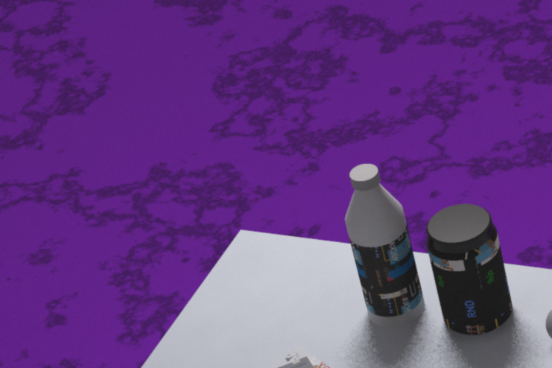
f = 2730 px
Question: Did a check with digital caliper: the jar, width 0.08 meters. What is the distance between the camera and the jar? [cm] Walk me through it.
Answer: Actual size = 8.0 cm (as stated)
Edges: (434, 276), (503, 262)
Apparent size = √((503 − 434)² + (276 − 262)²) = 70 px
Distance = focal length × actual size / apparent size = 2730 × 8.0 / 70 = 312.0 cm
